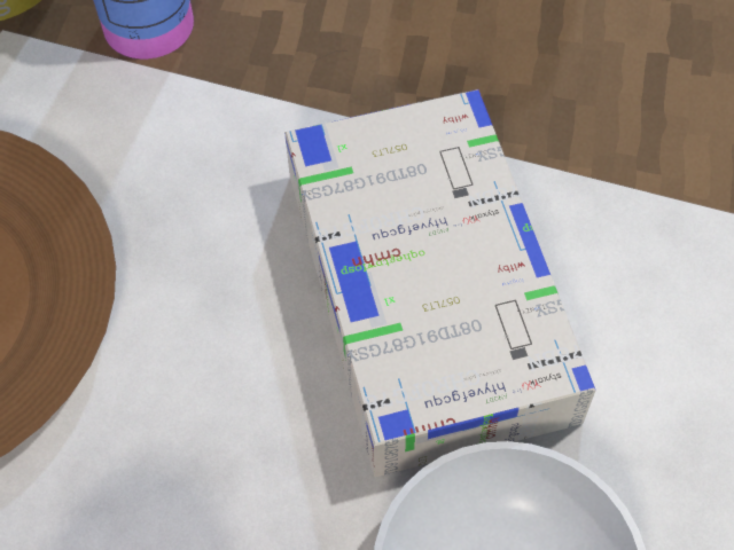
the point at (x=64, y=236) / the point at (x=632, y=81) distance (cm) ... 29
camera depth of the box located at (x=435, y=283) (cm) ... 50.4
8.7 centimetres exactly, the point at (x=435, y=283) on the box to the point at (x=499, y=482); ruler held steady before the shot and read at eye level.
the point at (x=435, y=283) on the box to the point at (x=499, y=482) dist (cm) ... 8.7
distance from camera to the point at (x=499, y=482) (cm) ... 48.6
